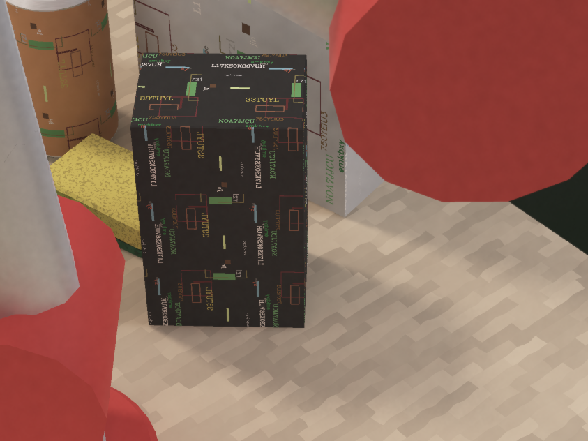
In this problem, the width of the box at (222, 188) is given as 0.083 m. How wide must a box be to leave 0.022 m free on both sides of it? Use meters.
0.127

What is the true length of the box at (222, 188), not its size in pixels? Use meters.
0.144

